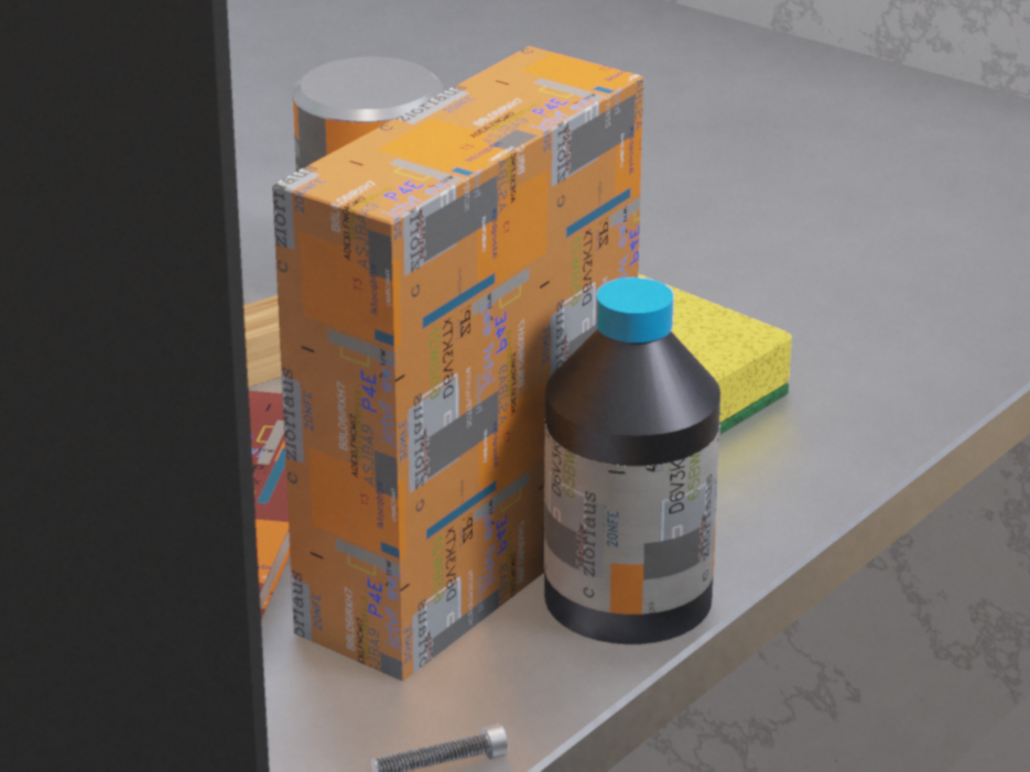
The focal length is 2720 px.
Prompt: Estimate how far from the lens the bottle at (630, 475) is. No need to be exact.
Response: 106cm.

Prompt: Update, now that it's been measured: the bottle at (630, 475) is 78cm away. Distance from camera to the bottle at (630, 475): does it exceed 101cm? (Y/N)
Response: N.

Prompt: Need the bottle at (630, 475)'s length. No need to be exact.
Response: 11cm.

